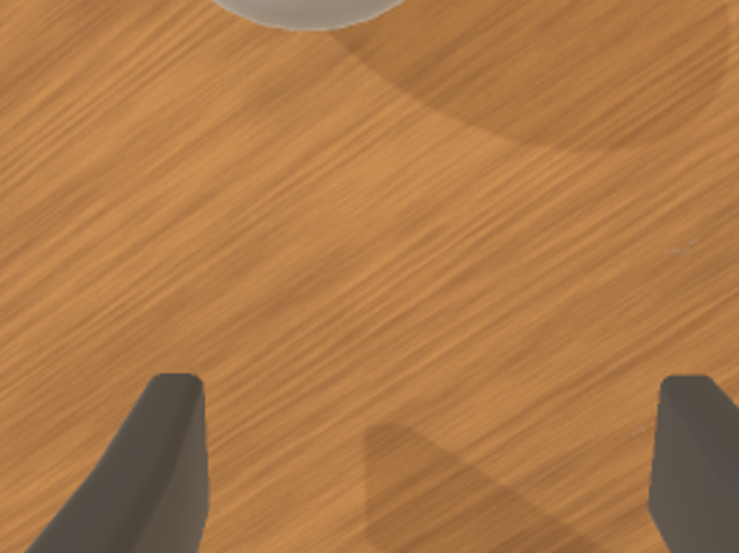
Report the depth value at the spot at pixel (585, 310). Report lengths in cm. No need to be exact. 17 cm
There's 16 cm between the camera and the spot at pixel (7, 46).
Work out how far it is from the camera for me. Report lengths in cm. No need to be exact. 16 cm
